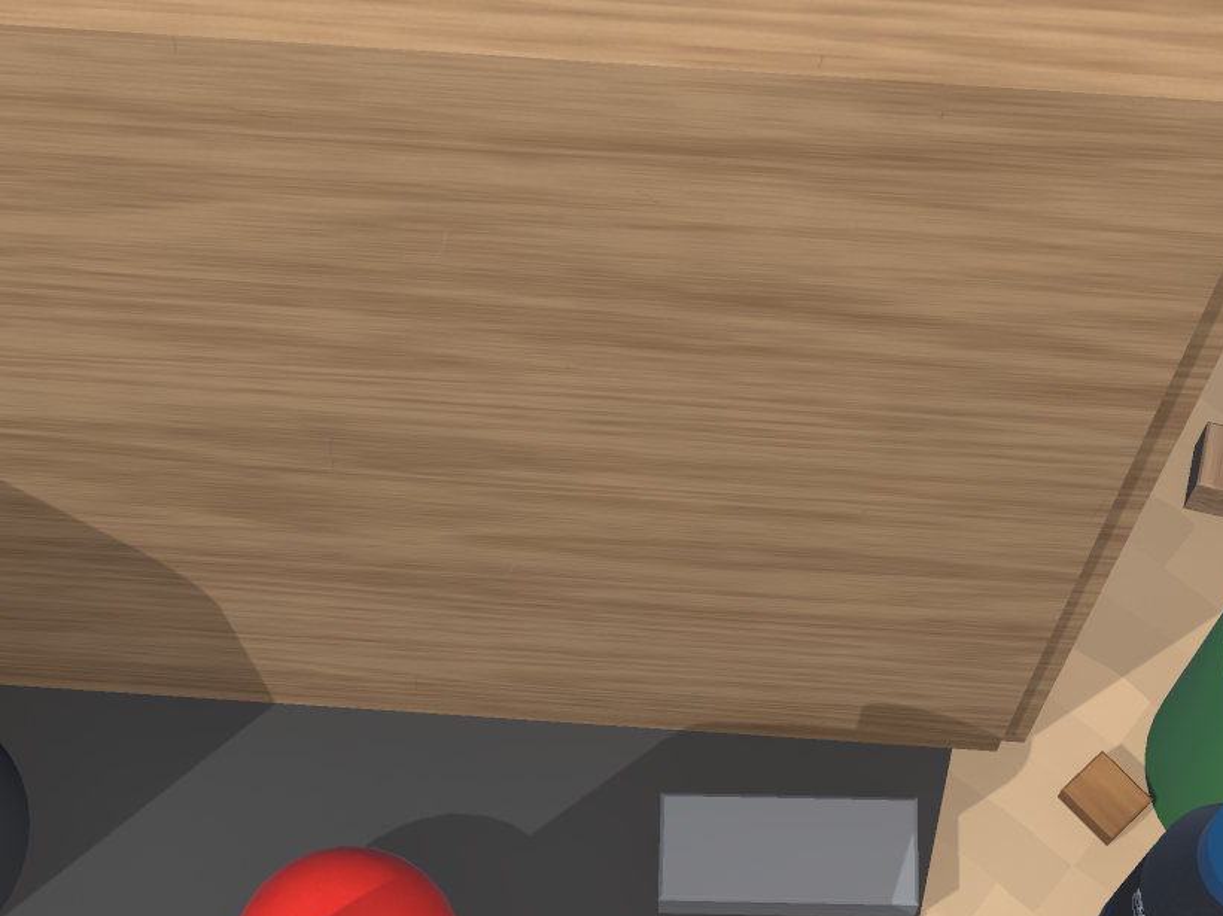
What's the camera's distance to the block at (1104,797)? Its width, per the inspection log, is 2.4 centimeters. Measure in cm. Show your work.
Actual size = 2.4 cm (as stated)
Edges: (1080, 773), (1129, 822)
Apparent size = sqrt((1129 - 1080)**2 + (822 - 773)**2) = 69 px
Focal length ~ 2300 px
Distance = focal length * actual size / apparent size = 2300 * 2.4 / 69 = 80.0 cm
